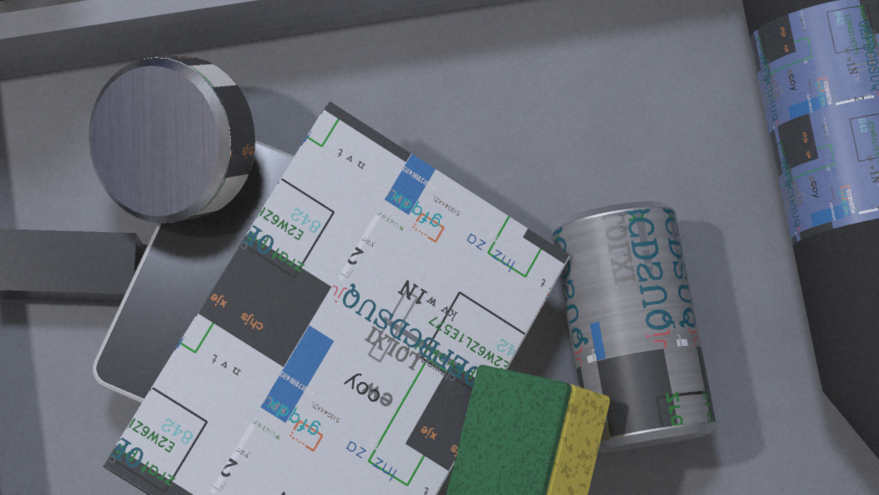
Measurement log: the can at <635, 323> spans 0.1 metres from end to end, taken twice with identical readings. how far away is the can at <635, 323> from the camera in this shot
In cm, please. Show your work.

Physical size ≈ 10.0 cm (as stated)
Edge pixels: (609, 205), (655, 444)
Apparent size = √((655 - 609)² + (444 - 205)²) = 243 px
Focal length ≈ 1960 px
Distance from the camera = focal length × physical size / apparent size = 1960 × 10.0 / 243 = 80.7 cm
